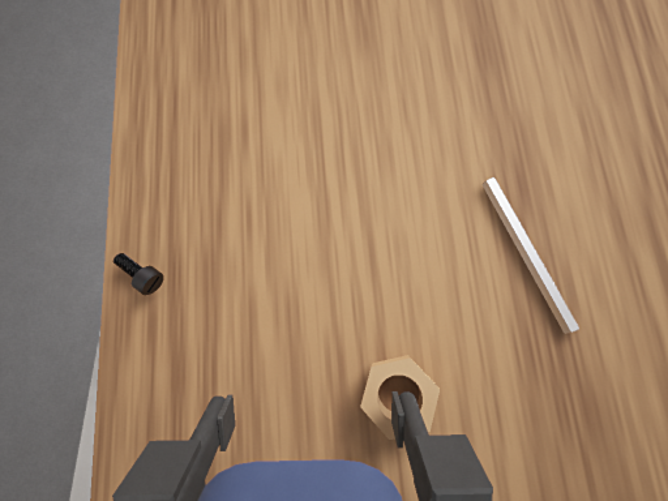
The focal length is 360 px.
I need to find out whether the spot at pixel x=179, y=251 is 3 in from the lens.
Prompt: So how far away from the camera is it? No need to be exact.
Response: I'd say 8 in.

